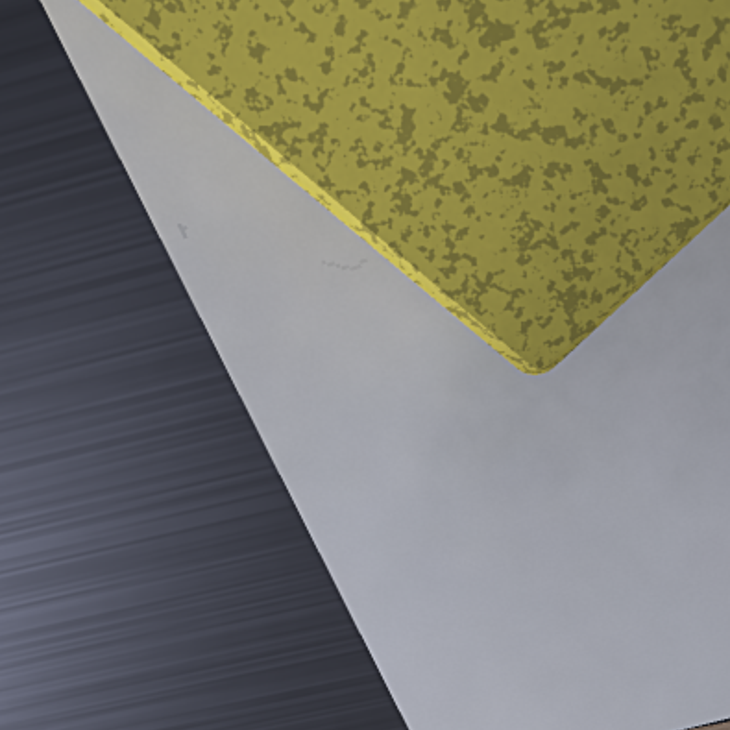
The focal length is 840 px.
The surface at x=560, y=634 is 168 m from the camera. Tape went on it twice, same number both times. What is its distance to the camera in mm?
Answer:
Roughly 168 mm. The 168 m figure must have the wrong number or unit.
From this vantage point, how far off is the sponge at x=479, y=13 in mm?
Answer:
86 mm
